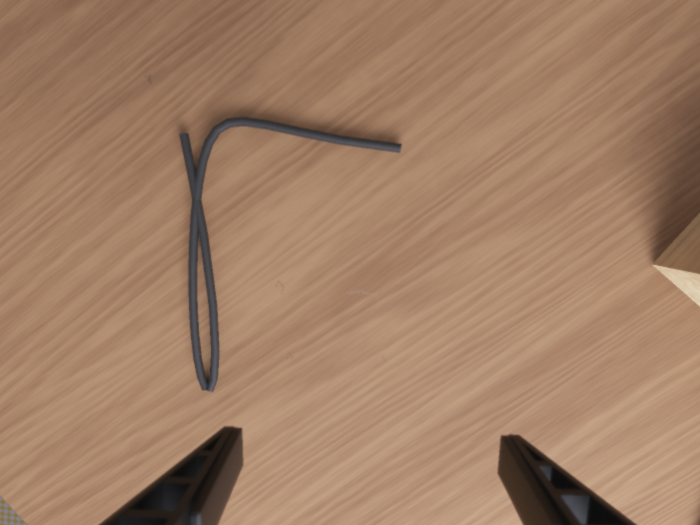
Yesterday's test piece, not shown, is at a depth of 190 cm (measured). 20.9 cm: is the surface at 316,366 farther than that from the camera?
no
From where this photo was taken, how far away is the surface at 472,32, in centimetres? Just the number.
15
